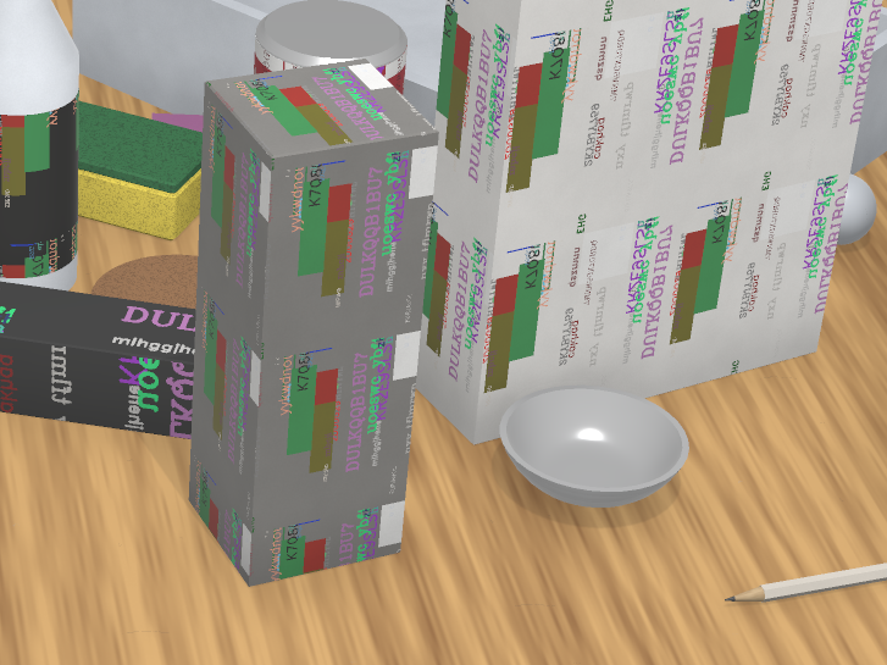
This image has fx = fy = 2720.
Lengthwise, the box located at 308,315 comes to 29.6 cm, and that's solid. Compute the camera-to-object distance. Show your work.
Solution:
Actual size = 29.6 cm (as stated)
Edge pixels: (303, 573), (323, 65)
Size in pixels = sqrt((323 - 303)**2 + (573 - 65)**2) = 508 px
Distance from the camera = focal length * actual size / size in pixels = 2720 * 29.6 / 508 = 158.5 cm
